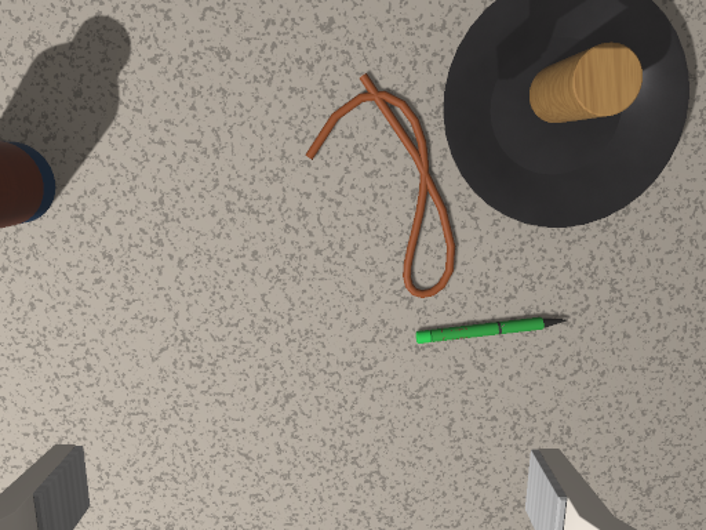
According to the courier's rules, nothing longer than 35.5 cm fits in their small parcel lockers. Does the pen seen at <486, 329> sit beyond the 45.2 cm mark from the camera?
Nope.
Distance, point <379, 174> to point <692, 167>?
~21.5 cm.
